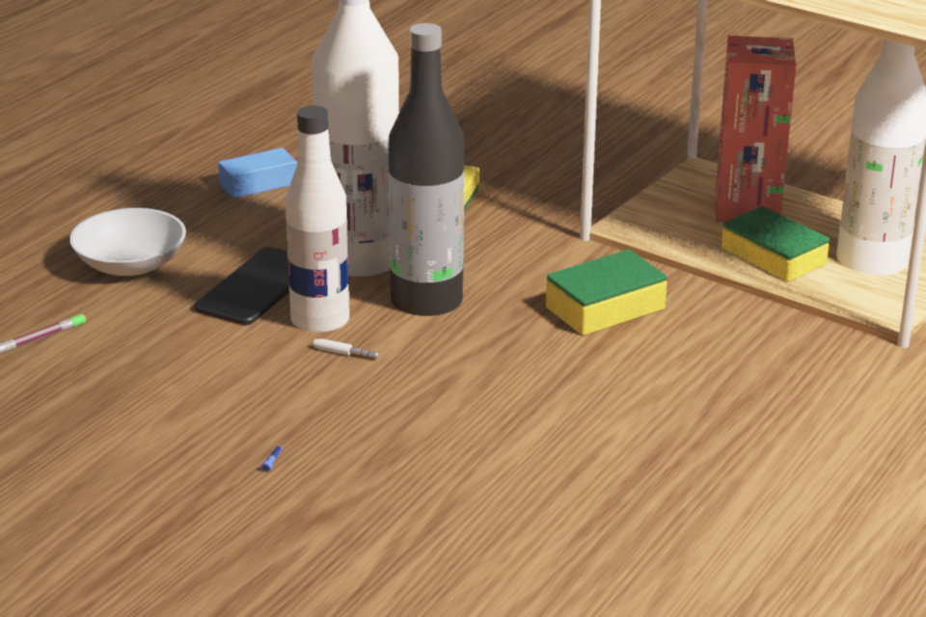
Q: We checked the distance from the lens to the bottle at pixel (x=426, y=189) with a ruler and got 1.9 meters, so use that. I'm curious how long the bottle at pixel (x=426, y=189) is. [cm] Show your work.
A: Depth = 190.0 cm (from the question)
Endpoints: (425, 23), (425, 315)
Size in pixels = 315 - 23 = 292 px
Focal length: about 1950 px
True size = depth * size in pixels / focal length = 190.0 * 292 / 1950 = 28.5 cm
